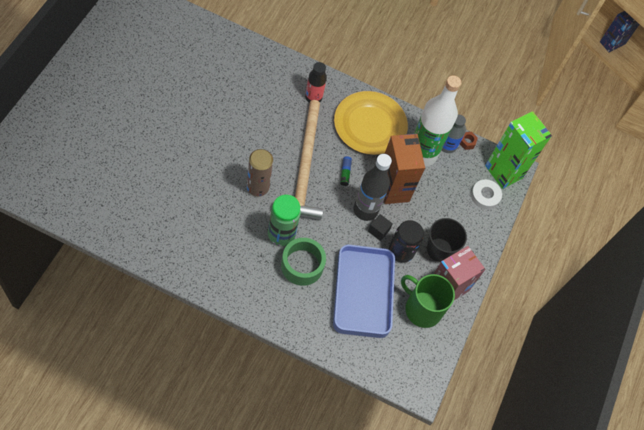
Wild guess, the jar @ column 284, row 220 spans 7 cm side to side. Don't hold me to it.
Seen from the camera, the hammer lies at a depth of 202 cm.
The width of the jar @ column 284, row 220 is 6 cm.
